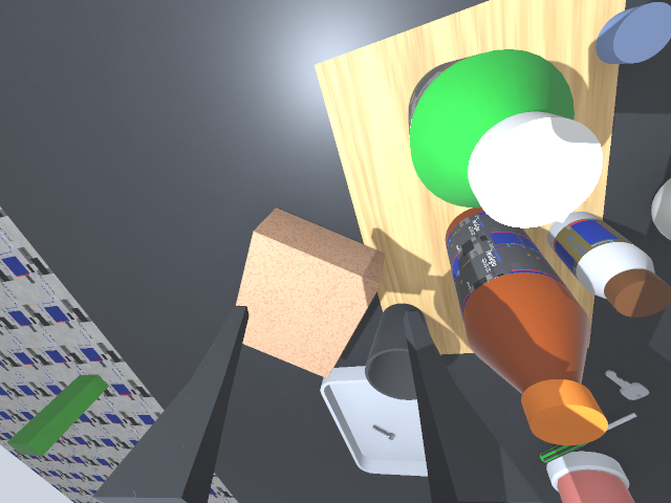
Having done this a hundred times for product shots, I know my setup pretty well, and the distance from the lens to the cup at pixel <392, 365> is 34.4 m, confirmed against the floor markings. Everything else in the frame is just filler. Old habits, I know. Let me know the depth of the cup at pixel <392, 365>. I think there's been a mix-up: it looks like 34.4cm, not 34.4 m.
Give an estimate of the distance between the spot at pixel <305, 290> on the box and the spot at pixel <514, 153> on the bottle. 23.8cm.
